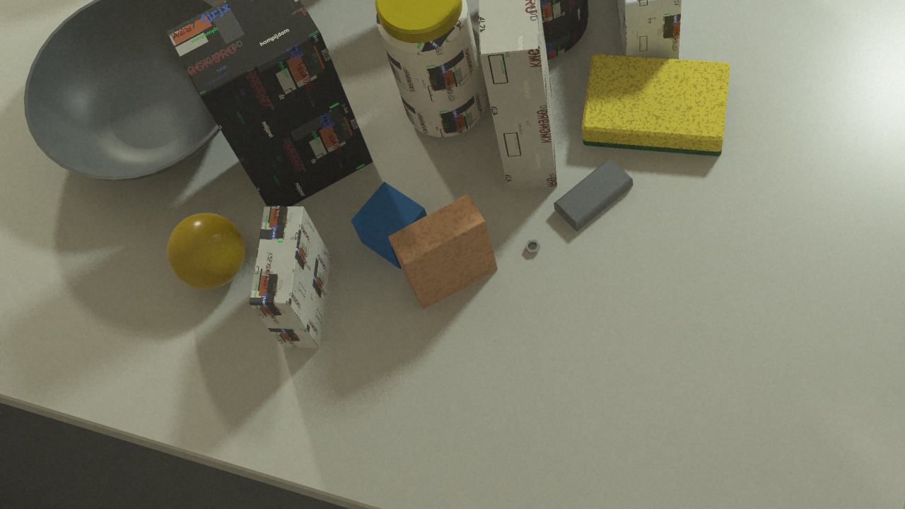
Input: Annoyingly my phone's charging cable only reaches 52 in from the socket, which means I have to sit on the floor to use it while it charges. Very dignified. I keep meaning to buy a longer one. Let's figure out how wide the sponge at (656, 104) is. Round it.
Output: 3 in
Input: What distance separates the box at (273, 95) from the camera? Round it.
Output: 33 in
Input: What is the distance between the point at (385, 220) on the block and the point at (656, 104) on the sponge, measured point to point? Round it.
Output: 9 in
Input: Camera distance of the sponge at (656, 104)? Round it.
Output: 36 in
